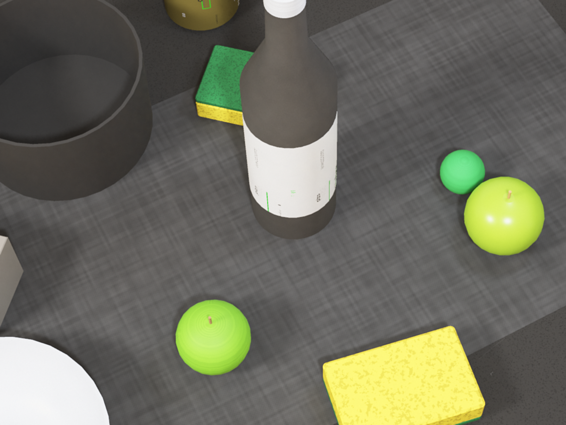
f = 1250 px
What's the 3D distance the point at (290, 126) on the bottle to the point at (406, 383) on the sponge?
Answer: 9.1 inches
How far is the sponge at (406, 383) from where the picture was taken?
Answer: 39.7 inches
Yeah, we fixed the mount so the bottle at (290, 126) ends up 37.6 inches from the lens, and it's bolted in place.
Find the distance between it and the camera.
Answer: 37.6 inches
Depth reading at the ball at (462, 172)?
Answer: 43.3 inches
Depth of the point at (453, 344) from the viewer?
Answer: 40.3 inches
